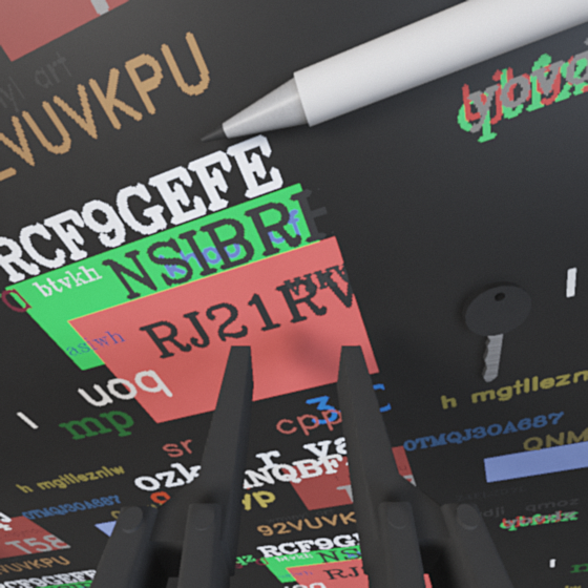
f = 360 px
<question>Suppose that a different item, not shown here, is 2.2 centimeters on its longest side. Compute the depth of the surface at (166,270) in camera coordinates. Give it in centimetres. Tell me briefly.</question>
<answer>13.9 centimeters.</answer>
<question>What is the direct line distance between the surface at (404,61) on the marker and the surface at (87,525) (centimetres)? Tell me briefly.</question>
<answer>Just about 32.9 centimeters.</answer>
